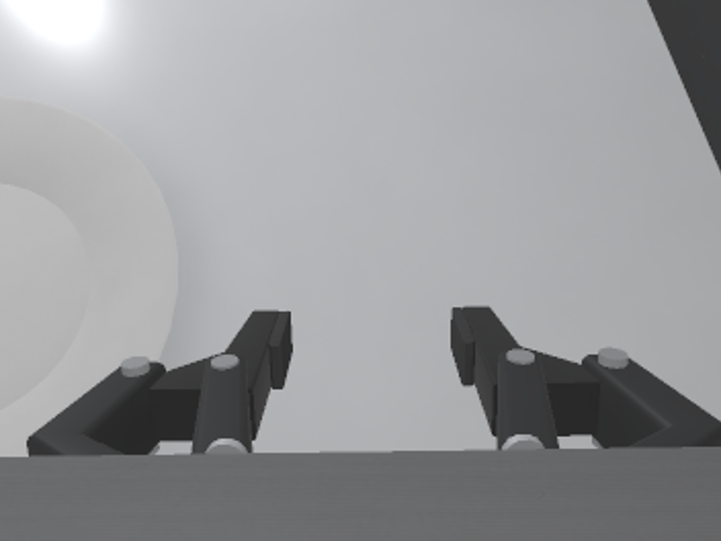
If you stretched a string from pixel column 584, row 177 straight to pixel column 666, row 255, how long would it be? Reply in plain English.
My estimate is 6.2 cm.

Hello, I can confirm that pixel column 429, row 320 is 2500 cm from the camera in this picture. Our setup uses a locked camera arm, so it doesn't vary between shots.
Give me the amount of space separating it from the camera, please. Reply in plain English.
It looks closer to 34.2 cm, so I'd double-check that 2500 cm.

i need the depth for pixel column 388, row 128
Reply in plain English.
I'd say 37.7 cm.

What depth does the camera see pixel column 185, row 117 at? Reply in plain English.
It's 37.2 cm away.

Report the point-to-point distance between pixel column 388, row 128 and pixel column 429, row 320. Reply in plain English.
11.8 cm or so.

